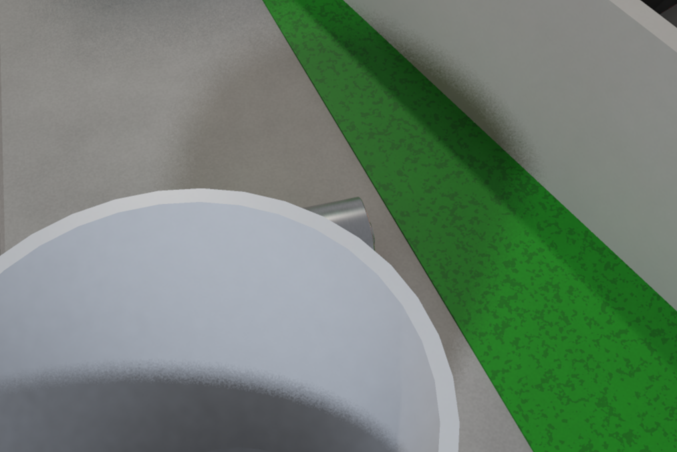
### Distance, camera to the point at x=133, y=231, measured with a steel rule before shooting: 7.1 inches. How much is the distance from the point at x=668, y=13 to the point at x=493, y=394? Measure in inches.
~5.9 inches

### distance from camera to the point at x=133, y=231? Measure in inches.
7.1 inches

